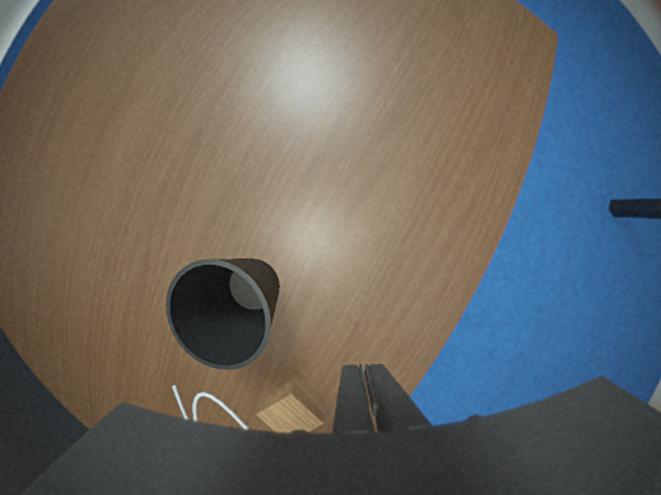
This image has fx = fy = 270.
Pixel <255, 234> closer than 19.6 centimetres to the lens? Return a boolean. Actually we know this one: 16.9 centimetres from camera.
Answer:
true
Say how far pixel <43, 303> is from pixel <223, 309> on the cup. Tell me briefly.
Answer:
I get 25.5 centimetres.
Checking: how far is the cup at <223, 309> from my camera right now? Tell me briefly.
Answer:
The camera is 15.1 centimetres from the cup at <223, 309>.
